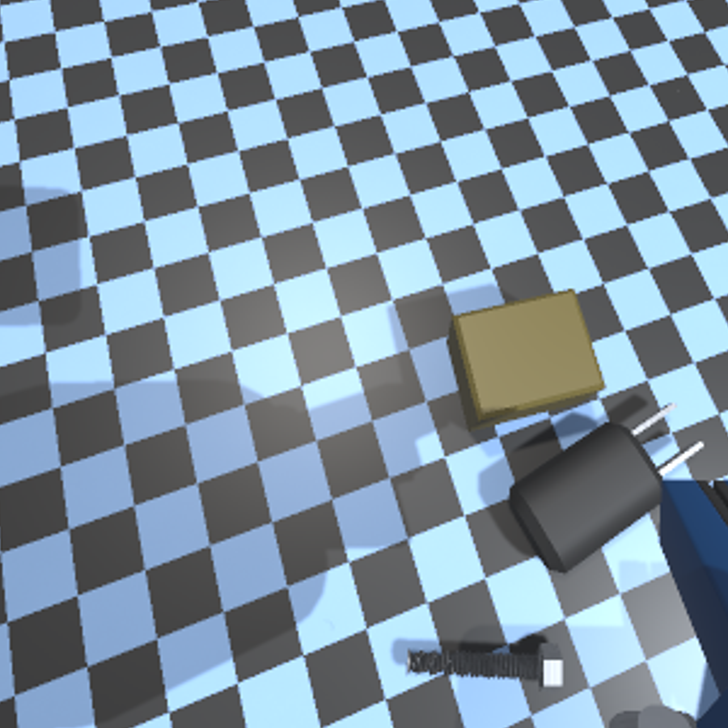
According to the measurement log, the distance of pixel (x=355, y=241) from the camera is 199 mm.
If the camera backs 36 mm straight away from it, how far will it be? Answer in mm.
235 mm
